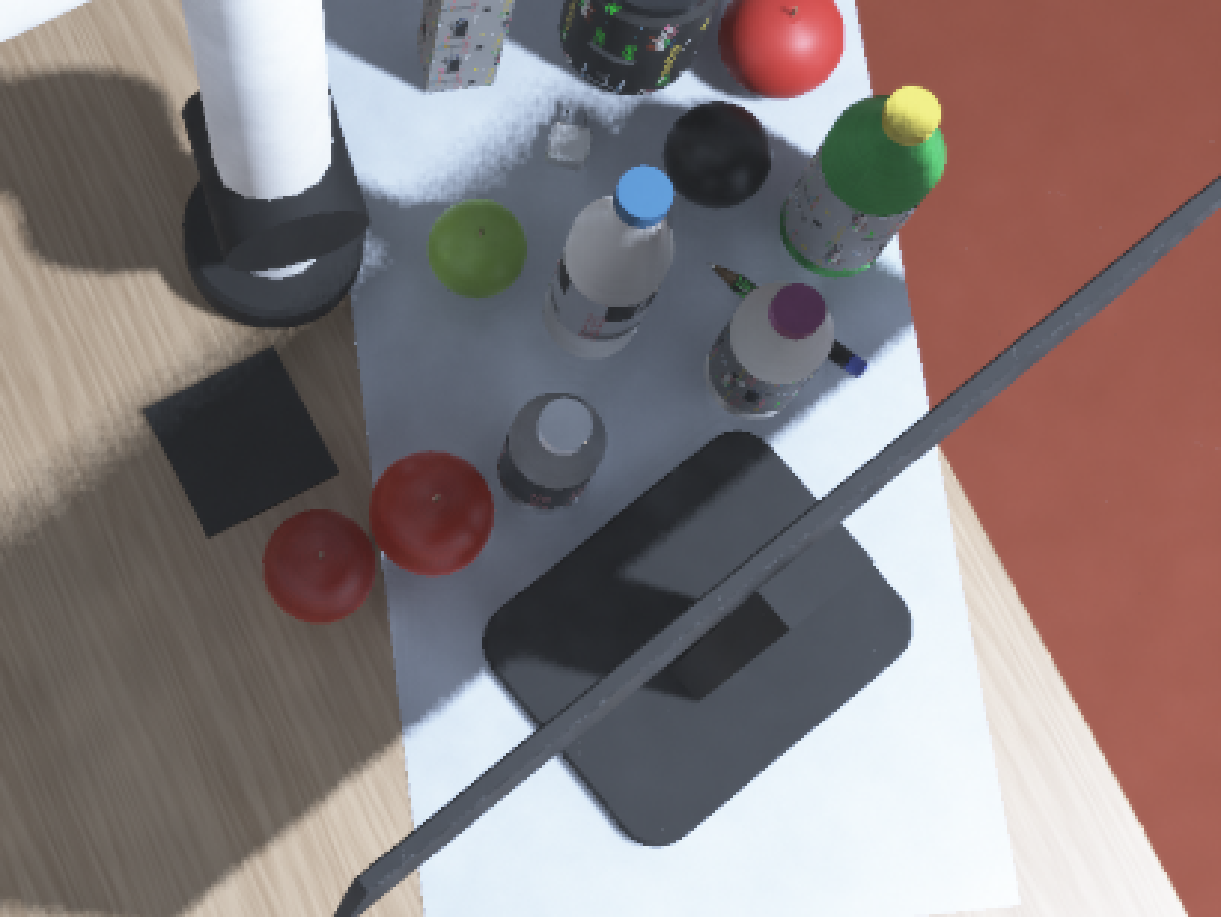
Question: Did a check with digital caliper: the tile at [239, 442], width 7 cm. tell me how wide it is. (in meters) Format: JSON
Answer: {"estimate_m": 0.07}

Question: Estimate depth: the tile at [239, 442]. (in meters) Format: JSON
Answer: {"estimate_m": 1.2}

